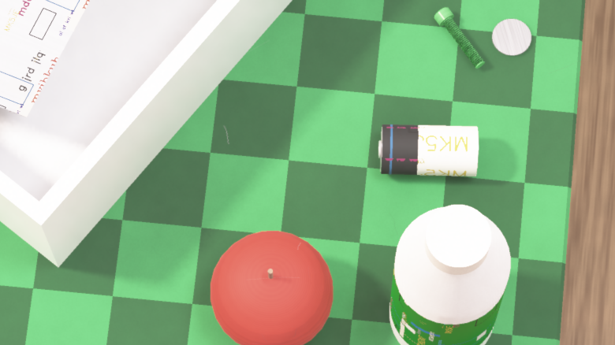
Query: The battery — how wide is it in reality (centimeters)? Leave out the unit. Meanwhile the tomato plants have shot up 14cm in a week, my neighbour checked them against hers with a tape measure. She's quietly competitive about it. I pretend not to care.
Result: 2.5
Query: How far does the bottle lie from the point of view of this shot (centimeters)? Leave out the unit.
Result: 103.6
